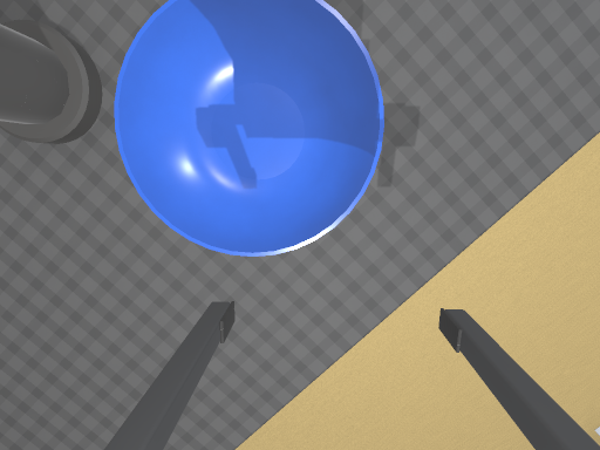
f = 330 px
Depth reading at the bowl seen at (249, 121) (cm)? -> 26.9
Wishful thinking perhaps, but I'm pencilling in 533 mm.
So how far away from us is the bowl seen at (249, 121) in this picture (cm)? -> 26.9
